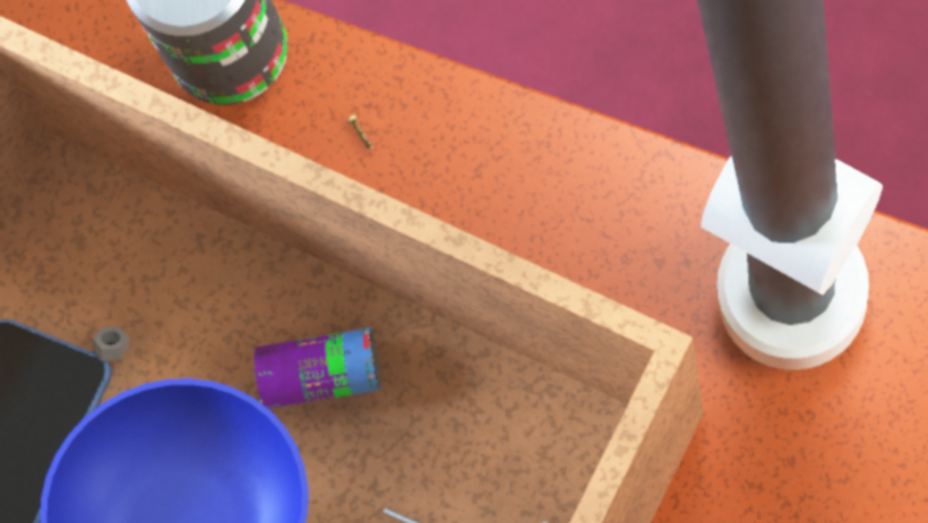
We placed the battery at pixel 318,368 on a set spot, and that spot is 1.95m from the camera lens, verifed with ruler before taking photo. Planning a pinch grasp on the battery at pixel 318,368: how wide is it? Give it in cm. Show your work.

Distance from the camera = 195.0 cm (as stated)
Edges: (312, 339), (322, 398)
Apparent size = √((322 - 312)² + (398 - 339)²) = 60 px
Focal length ≈ 2920 px
Physical size = distance from the camera × apparent size / focal length = 195.0 × 60 / 2920 = 4.0 cm
